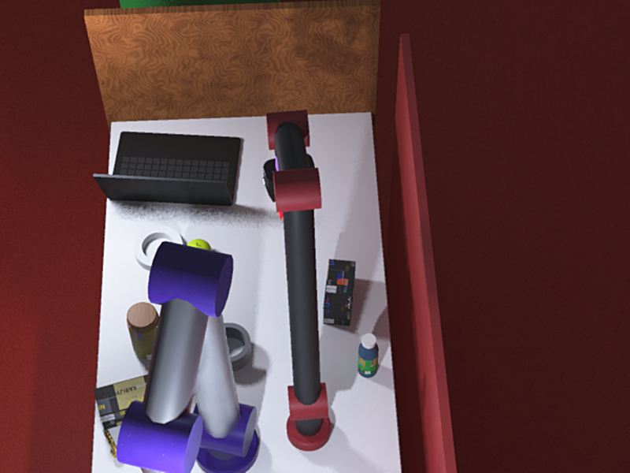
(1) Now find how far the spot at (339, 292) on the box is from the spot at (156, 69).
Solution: 71 cm.
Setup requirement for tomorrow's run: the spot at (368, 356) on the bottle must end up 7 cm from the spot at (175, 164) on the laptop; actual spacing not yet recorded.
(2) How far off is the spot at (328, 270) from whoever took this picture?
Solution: 301 cm.
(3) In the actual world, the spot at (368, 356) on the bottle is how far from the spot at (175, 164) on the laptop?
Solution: 74 cm.
